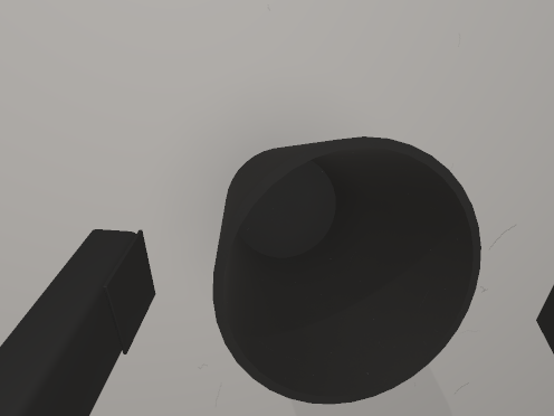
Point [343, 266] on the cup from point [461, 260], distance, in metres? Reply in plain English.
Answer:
The distance from point [343, 266] on the cup to point [461, 260] is 0.071 m.
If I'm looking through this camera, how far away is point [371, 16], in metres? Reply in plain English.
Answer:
Point [371, 16] has a depth from the camera of 0.216 m.
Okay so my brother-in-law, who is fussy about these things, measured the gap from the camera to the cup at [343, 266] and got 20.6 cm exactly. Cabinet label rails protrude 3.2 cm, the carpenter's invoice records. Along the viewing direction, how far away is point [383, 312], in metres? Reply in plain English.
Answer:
The camera is separated from point [383, 312] by 0.169 m.
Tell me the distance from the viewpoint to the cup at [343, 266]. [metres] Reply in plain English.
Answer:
The range from the camera to the cup at [343, 266] is 0.206 m.
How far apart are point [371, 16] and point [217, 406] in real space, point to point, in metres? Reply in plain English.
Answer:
The vector from point [371, 16] to point [217, 406] has a length of 0.228 m.
